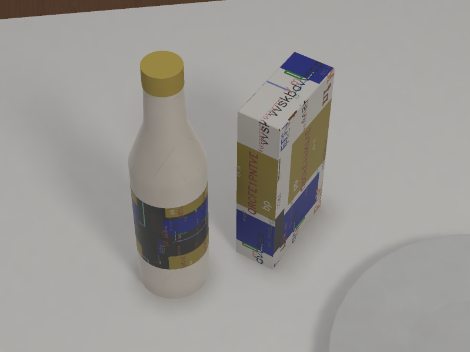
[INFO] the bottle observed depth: 708 mm
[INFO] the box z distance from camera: 739 mm
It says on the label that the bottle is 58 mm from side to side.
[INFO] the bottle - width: 58 mm
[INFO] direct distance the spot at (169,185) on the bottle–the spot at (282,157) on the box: 91 mm
